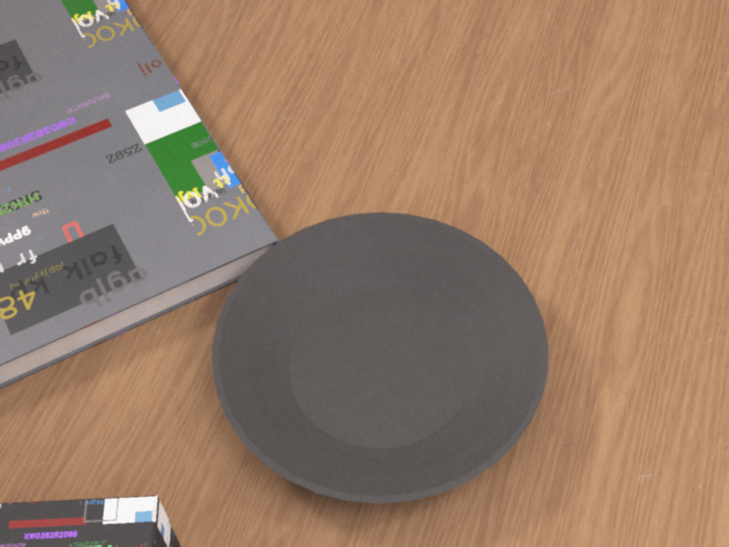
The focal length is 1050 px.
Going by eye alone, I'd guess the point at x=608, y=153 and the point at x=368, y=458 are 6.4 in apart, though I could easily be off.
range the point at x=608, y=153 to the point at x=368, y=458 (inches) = 8.5
